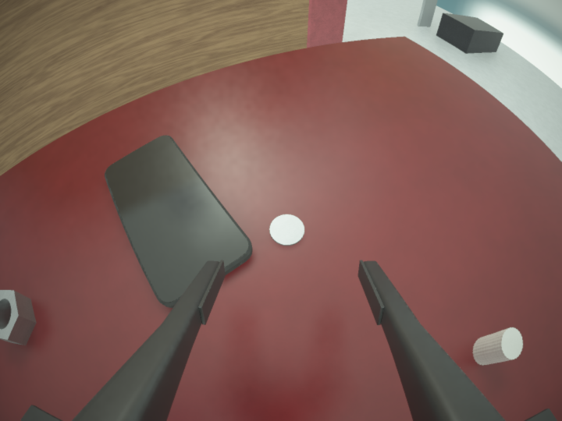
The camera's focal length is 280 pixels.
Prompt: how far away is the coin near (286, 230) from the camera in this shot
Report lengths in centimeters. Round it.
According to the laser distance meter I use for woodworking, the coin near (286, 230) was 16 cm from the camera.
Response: According to the information above, 16 cm.

